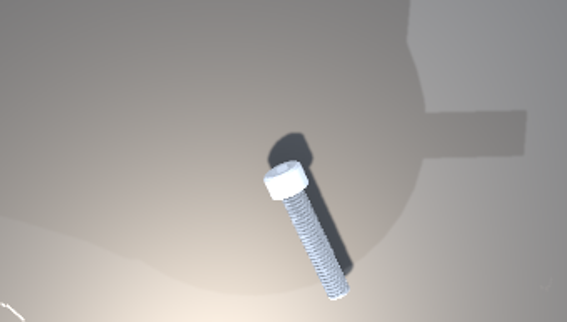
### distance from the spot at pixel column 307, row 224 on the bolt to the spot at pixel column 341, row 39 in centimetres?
4.3 cm.

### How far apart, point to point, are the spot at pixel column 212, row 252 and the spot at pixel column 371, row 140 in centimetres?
4.8 cm.

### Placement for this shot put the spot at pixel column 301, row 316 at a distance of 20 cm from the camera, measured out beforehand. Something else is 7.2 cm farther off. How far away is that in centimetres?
27.2 cm.

